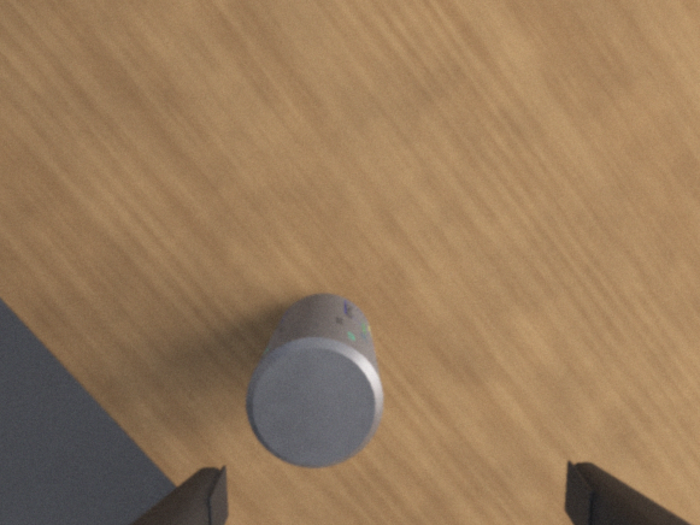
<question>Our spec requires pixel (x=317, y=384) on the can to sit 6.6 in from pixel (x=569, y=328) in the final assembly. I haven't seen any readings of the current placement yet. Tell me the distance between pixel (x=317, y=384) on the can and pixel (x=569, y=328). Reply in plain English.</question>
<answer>Going straight from pixel (x=317, y=384) on the can to pixel (x=569, y=328) covers 8.4 in.</answer>
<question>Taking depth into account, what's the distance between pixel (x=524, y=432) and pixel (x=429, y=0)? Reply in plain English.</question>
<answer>The segment joining pixel (x=524, y=432) and pixel (x=429, y=0) has a length of 12.1 in.</answer>
